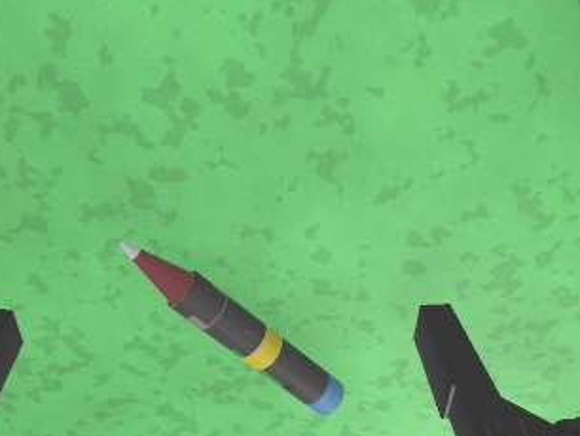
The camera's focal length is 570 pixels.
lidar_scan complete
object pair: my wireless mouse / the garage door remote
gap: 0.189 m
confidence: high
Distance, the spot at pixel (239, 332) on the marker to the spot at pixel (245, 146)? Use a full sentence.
Measured in 3D, the distance from the spot at pixel (239, 332) on the marker to the spot at pixel (245, 146) is 0.064 m.
